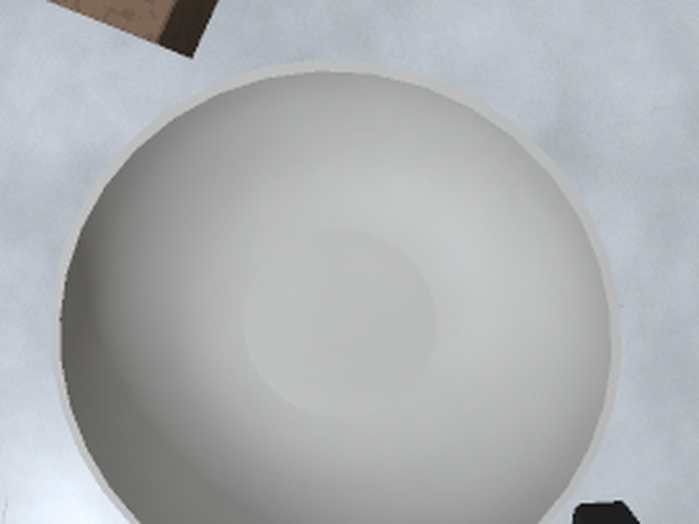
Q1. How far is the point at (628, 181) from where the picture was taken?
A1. 229 mm

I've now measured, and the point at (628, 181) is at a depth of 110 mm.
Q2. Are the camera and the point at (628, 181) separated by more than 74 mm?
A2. Yep

